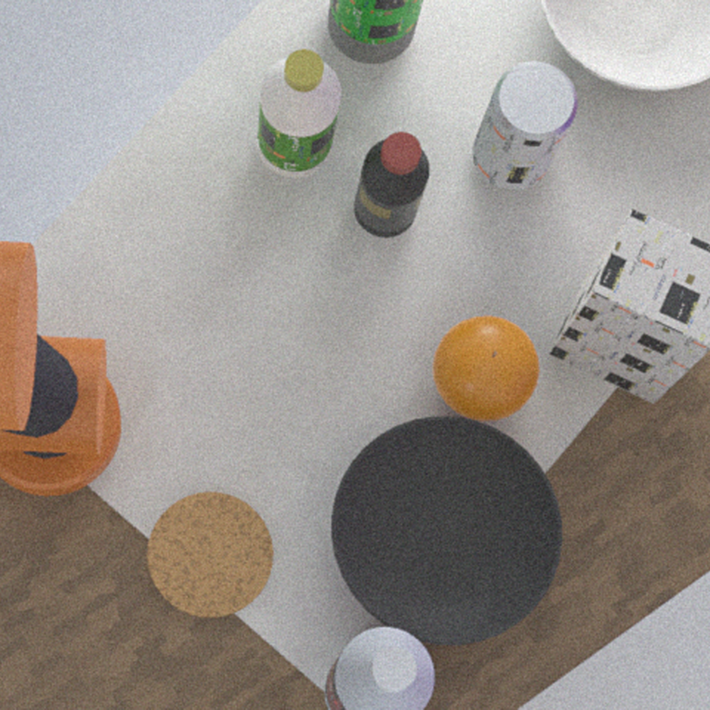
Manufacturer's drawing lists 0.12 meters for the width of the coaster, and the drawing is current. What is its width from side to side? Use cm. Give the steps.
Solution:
Actual size ≈ 12.0 cm (as stated)
Answer: 12.0 cm
